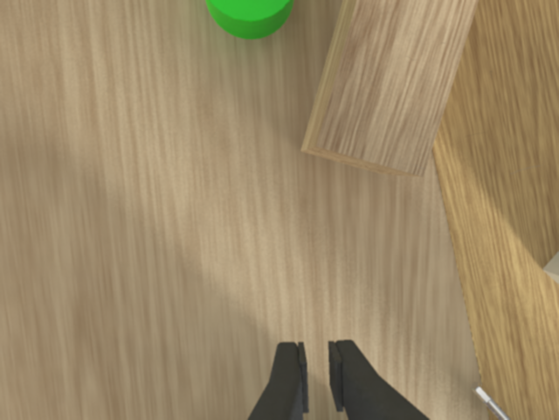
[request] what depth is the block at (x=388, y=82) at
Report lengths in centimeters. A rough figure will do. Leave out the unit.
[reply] 14
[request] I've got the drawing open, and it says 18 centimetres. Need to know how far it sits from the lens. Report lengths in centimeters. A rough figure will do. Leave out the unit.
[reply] 18
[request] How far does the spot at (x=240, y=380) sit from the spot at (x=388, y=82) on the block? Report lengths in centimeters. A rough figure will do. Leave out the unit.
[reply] 21
